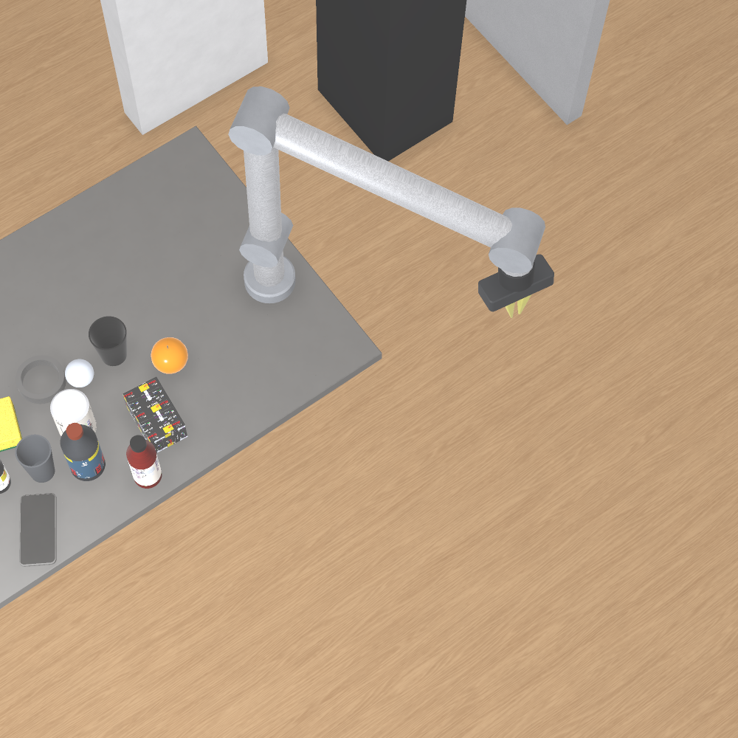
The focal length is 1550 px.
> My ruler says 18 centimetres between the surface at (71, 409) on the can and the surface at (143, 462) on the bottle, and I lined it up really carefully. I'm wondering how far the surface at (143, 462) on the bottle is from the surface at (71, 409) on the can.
18 centimetres
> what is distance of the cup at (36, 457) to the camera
295 centimetres
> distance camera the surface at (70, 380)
300 centimetres
